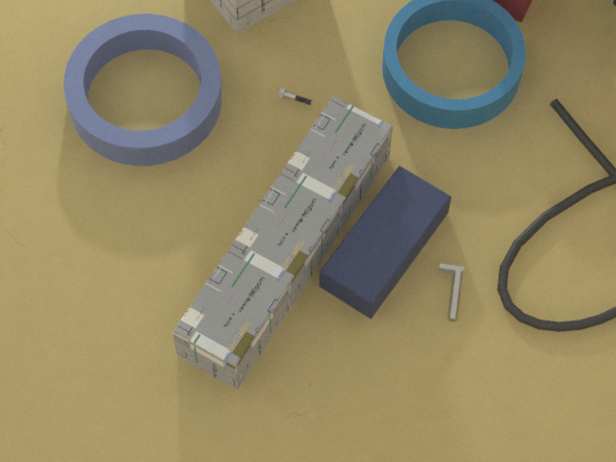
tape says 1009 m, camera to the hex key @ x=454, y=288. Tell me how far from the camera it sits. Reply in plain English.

1009 m can't be right. It looks like about 1009 mm.

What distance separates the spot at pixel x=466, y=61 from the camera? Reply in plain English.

1088 mm from the camera.

